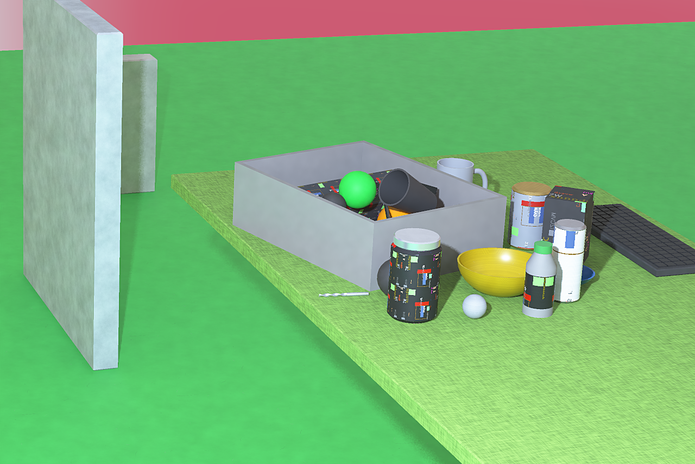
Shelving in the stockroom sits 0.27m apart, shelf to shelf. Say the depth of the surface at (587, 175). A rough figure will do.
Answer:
Relative to the camera, the surface at (587, 175) sits at a depth of 6.3m.
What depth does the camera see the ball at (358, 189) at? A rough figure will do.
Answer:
The z-distance from the camera to the ball at (358, 189) is 3.3m.
